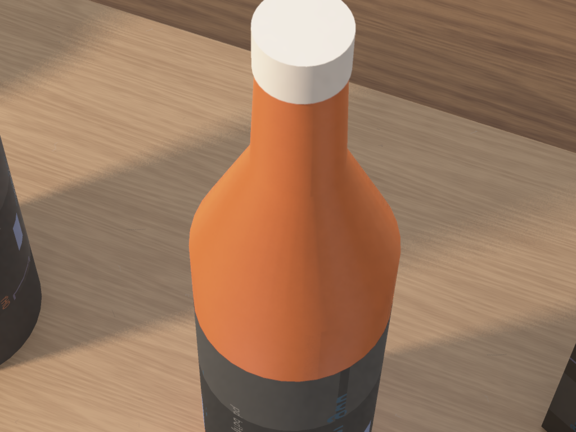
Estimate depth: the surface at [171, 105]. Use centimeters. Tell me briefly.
Roughly 75 cm from the viewpoint.

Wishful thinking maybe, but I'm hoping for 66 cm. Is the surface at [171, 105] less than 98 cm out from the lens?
yes

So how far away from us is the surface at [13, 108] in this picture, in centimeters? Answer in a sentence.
That's 74 cm.

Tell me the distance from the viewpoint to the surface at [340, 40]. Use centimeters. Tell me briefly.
Maybe 38 cm.

